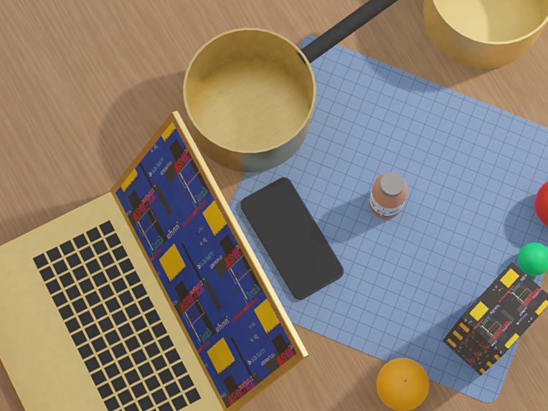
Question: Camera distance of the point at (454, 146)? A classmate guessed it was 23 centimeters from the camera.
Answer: 186 centimeters

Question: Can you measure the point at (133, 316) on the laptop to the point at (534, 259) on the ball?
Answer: 52 centimeters

